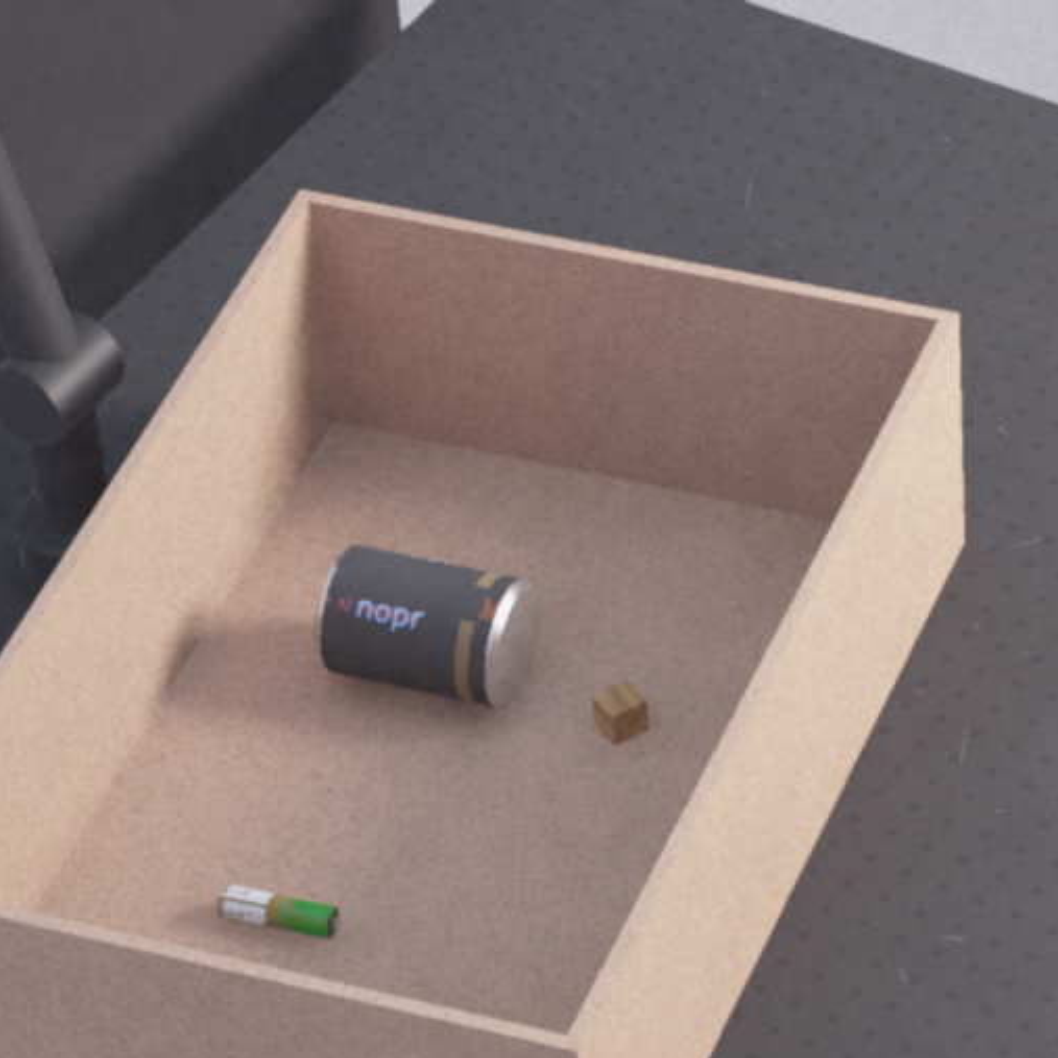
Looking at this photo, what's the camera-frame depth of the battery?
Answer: 3.4 m
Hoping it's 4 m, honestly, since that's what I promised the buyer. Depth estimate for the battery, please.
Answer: 3.4 m
